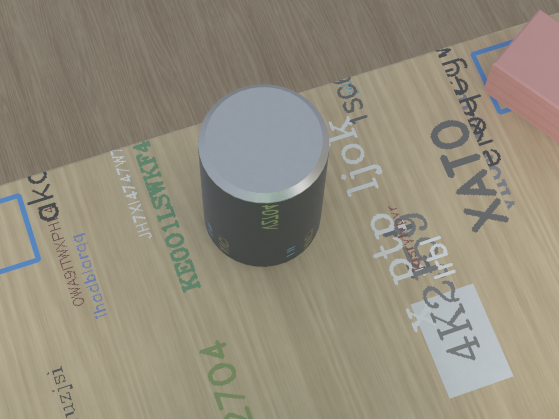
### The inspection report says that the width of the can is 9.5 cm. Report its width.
9.5 cm

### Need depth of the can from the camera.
approx. 102.1 cm

